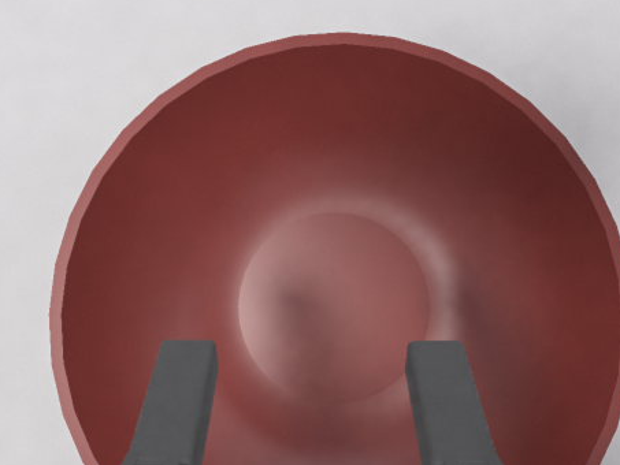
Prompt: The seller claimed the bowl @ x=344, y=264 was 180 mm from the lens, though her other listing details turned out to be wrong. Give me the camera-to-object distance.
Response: 187 mm

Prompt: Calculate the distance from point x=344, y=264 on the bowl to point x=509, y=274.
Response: 48 mm

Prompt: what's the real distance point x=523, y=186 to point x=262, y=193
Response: 74 mm

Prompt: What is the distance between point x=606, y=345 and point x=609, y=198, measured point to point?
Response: 58 mm

